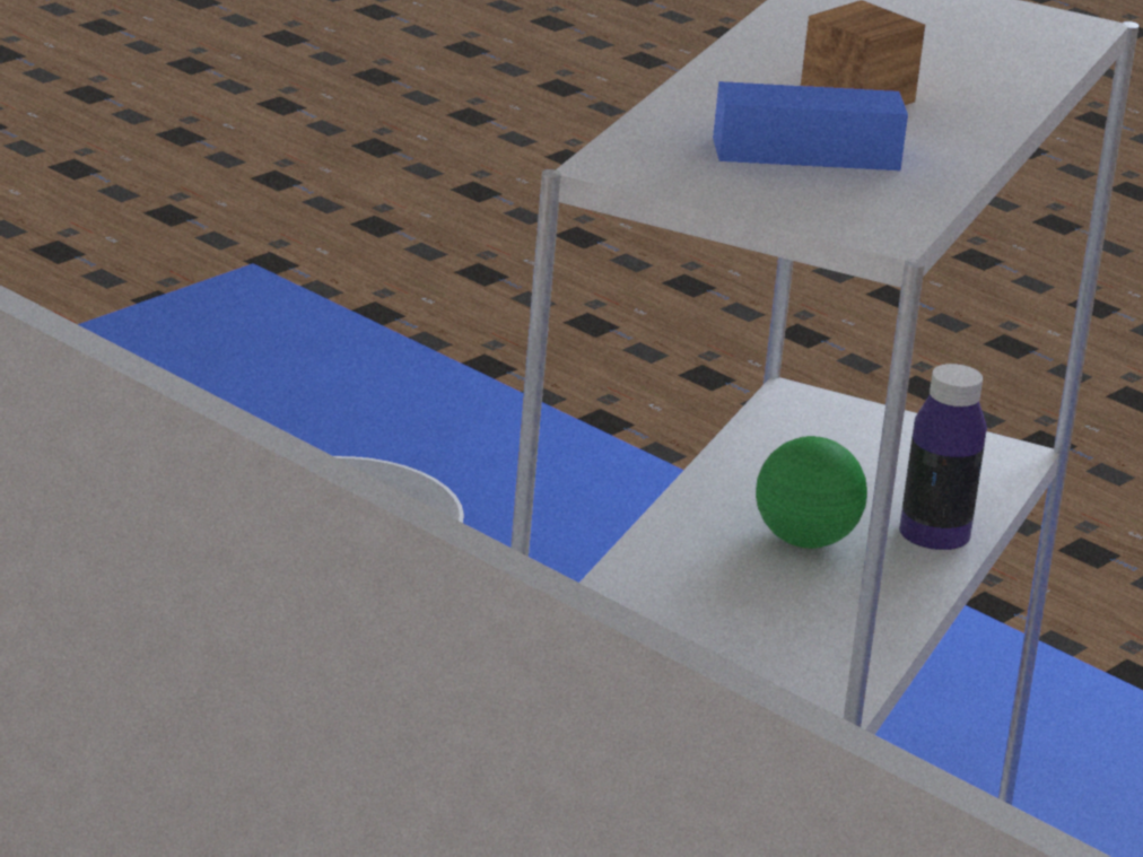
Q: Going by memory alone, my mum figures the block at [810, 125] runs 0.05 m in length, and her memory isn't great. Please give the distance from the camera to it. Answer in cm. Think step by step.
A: Physical span ≈ 10.2 cm
Opposite edges: (715, 121), (905, 131)
Span in pixels = sqrt((905 - 715)^2 + (131 - 121)^2) = 190 px
Focal length ≈ 3430 px
Depth = focal length * physical span / span in pixels = 3430 * 10.2 / 190 = 184.1 cm
